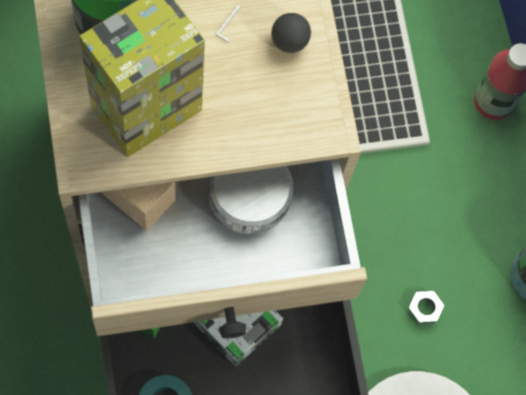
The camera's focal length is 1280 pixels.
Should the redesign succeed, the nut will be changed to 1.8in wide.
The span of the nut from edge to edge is 1.5in.
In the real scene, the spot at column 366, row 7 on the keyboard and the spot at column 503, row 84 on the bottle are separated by 9.4in, point to point.
